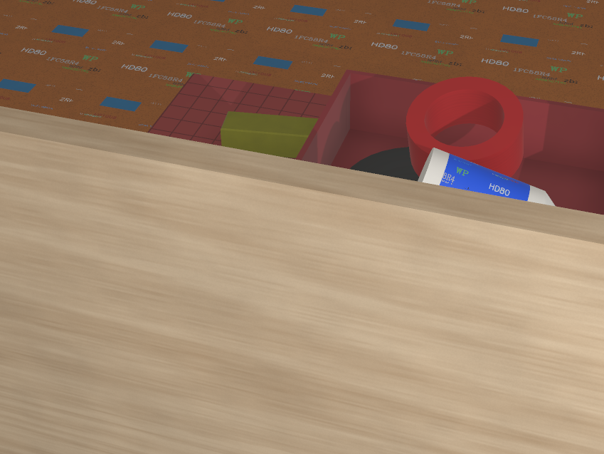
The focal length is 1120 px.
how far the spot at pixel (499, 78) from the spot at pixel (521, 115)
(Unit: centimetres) 208.7 centimeters
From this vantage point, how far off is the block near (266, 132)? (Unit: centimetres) 120 centimeters
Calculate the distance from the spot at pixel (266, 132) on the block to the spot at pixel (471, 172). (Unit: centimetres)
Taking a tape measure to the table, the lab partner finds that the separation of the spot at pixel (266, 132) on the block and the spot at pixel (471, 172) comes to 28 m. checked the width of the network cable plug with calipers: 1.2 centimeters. That 28 m doesn't fit this picture. I'd estimate 28 centimeters.
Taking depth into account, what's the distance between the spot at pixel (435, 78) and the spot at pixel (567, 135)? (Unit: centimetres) 196.5 centimeters
